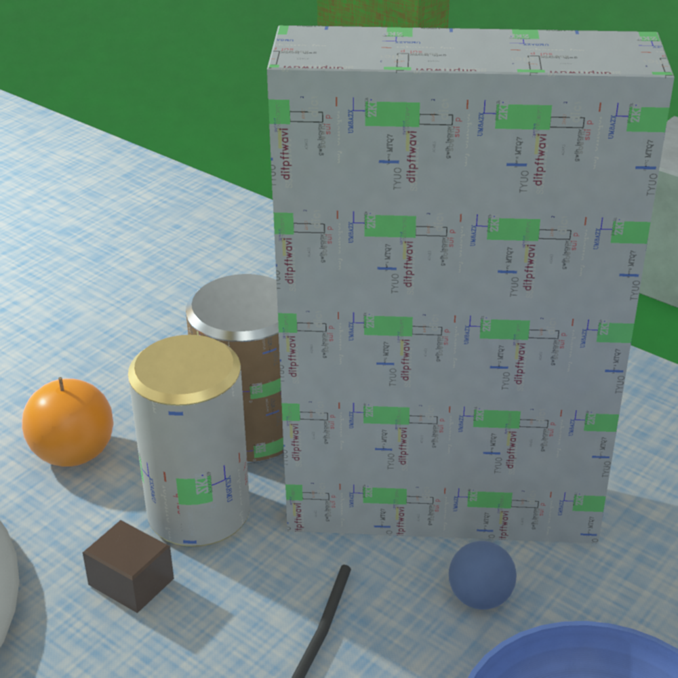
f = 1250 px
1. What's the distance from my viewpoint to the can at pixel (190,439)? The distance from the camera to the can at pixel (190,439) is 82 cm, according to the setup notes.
82 cm
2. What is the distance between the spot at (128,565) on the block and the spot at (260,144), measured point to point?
216 cm
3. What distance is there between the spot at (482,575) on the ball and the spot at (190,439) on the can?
21 cm
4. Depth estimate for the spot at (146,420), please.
82 cm
